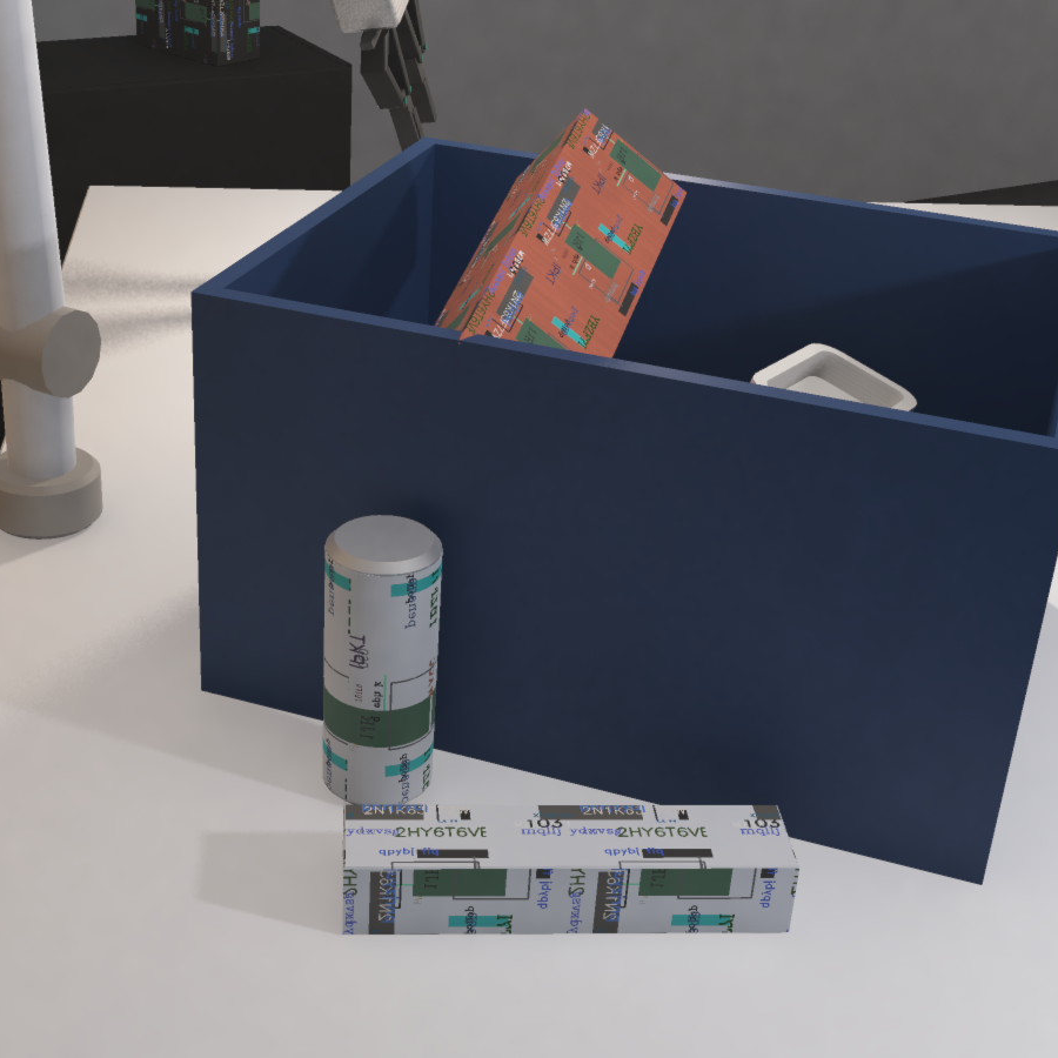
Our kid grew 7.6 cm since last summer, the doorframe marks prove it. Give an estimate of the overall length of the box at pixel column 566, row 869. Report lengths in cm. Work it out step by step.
Distance ~ 76.2 cm
Endpoints: (342, 869), (798, 869)
Apparent size = 798 - 342 = 456 px
Focal length ~ 1790 px
Physical size = distance * apparent size / focal length = 76.2 * 456 / 1790 = 19.4 cm
